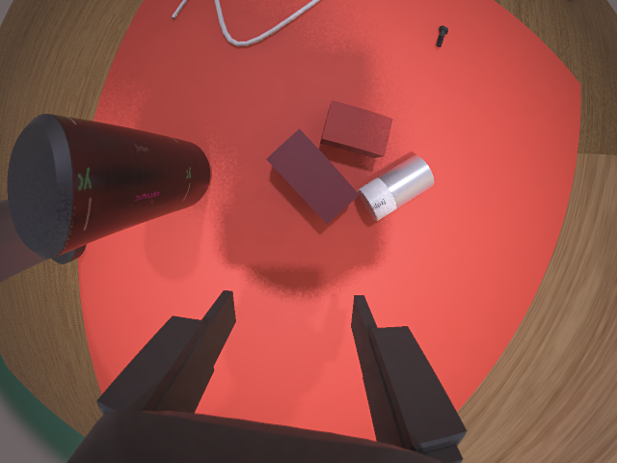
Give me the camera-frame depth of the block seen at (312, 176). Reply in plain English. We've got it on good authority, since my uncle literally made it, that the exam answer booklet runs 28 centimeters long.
I'd say 14.9 centimeters.
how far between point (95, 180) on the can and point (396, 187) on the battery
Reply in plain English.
It's about 16.1 centimeters.
